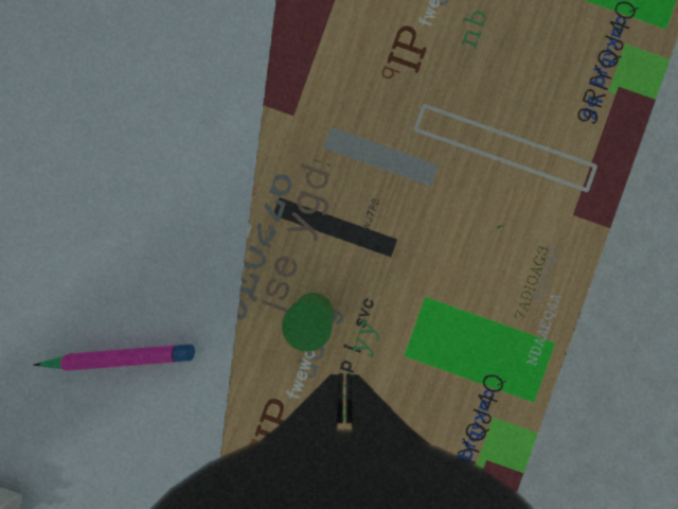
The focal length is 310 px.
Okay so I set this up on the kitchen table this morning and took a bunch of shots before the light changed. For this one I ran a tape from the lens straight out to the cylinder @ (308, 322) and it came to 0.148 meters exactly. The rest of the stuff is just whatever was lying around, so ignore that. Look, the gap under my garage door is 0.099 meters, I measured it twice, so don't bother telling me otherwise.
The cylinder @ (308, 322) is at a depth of 0.148 meters.
